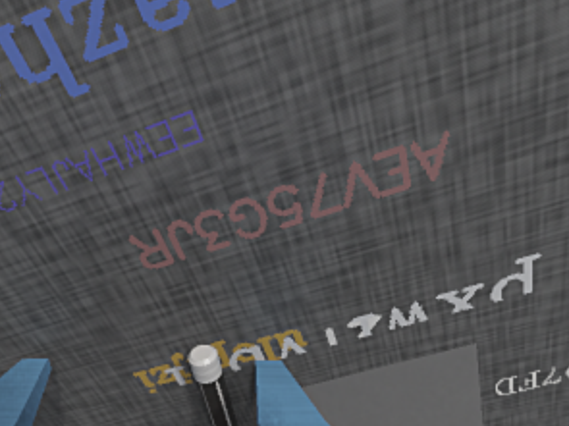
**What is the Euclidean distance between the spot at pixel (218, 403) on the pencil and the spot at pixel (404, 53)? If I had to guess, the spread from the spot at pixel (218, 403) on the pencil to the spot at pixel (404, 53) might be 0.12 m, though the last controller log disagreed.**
about 0.098 m

